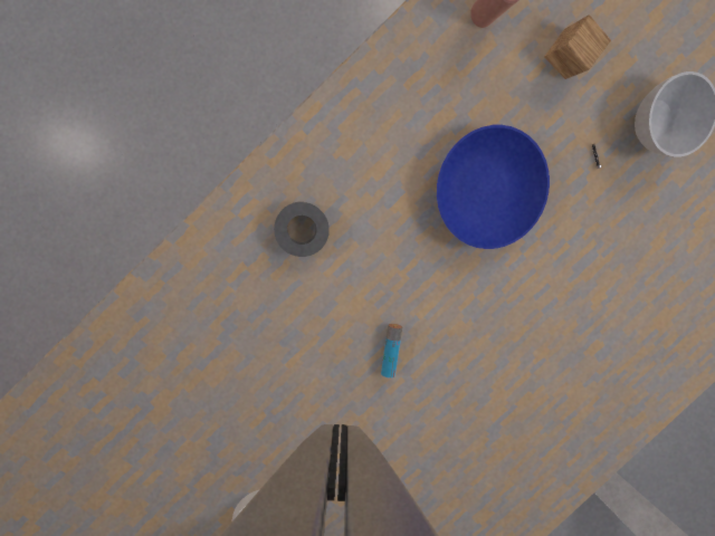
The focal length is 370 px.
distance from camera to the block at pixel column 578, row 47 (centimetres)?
39.3 cm

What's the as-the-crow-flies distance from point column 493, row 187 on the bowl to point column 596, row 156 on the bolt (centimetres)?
13.9 cm

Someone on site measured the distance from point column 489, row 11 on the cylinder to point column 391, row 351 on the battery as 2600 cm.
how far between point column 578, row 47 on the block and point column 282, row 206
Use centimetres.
35.8 cm

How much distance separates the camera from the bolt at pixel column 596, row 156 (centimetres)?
46 cm

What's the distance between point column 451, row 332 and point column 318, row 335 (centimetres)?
17.2 cm

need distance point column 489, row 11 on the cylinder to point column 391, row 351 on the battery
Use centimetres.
Roughly 38 cm. The 2600 cm figure must have the wrong number or unit.

